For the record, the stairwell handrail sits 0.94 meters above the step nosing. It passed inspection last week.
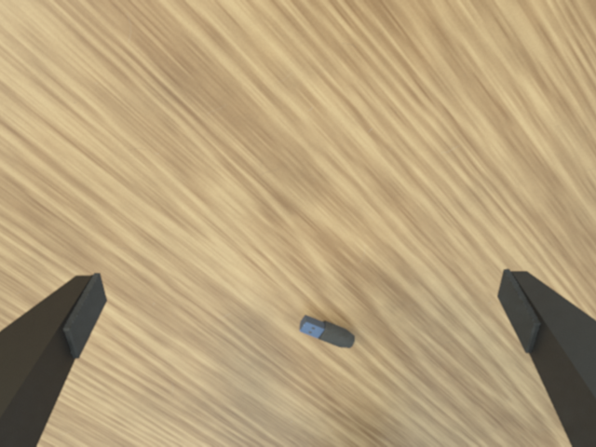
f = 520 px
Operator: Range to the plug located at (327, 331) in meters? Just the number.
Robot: 0.29
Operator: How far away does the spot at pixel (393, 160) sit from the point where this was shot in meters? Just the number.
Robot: 0.25
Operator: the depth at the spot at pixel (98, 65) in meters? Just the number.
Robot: 0.22
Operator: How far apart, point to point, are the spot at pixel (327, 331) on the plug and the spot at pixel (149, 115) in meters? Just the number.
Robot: 0.15
